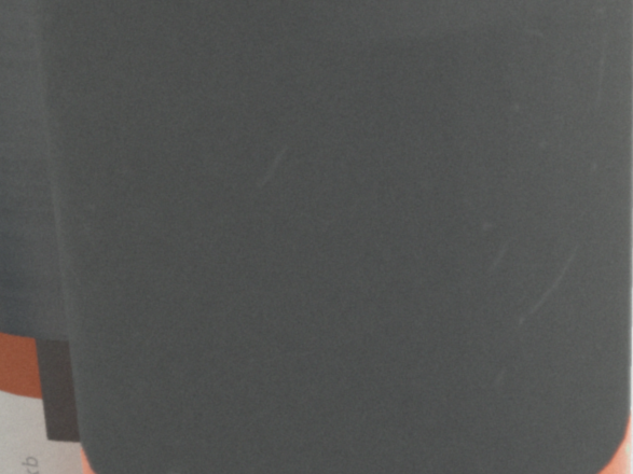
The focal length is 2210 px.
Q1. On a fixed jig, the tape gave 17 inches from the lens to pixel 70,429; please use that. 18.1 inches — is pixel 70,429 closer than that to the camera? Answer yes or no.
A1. yes

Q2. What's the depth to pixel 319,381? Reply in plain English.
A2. The depth is 12.9 inches.

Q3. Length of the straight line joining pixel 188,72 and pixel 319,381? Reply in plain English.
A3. I get 2 inches.

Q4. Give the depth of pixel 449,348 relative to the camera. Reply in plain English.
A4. It's 12.9 inches away.

